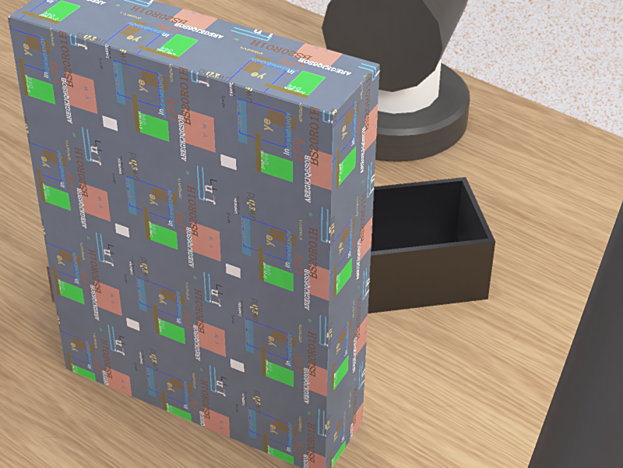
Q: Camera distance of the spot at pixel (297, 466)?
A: The camera is 84 cm from the spot at pixel (297, 466).
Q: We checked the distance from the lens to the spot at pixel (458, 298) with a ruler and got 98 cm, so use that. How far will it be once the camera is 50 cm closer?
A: It works out to 48 cm.
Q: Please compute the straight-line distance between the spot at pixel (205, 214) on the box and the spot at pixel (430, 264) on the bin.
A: I get 25 cm.
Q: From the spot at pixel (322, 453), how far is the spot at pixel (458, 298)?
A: 21 cm
